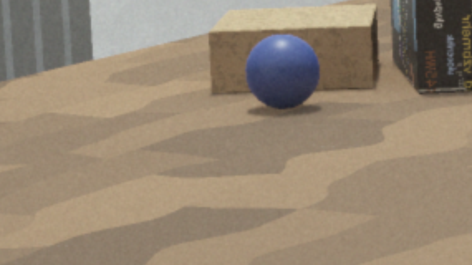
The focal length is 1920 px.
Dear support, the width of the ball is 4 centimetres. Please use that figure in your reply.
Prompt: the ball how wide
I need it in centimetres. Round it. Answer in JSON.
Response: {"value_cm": 4}

